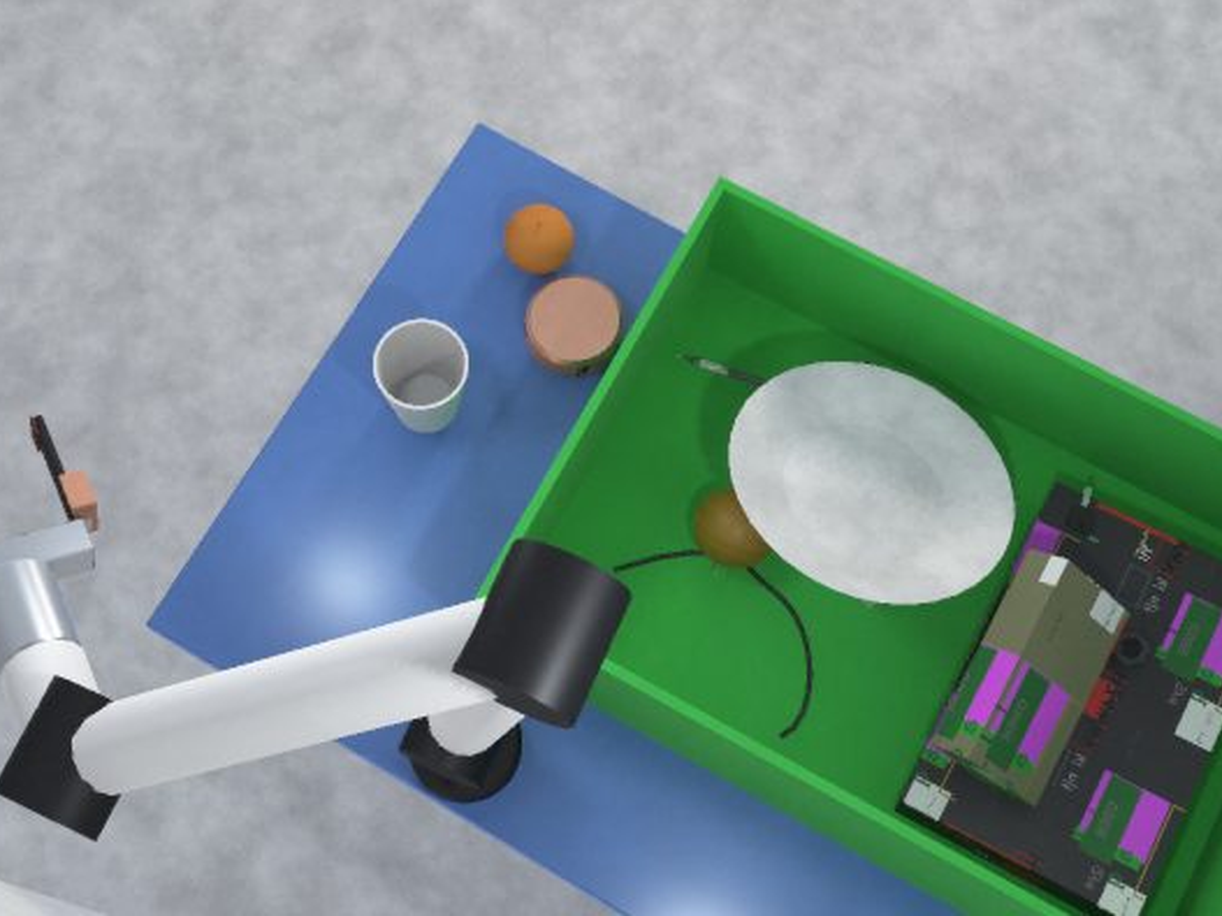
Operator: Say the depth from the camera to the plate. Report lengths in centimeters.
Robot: 157
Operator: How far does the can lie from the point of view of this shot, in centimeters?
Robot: 170
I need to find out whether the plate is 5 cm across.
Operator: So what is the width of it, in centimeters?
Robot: 23
